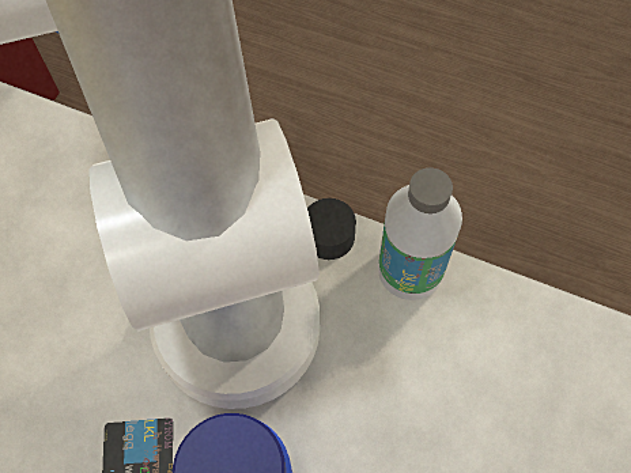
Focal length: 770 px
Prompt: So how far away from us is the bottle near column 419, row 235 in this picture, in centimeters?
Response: 55.9 cm.

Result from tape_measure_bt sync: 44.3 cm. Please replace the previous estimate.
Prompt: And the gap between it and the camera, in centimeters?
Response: Depth: 44.3 cm.

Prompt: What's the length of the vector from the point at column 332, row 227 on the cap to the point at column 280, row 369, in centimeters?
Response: I get 10.4 cm.

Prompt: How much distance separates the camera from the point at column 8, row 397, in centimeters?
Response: That's 49.5 cm.

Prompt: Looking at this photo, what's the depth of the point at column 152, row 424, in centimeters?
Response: The depth is 48.6 cm.

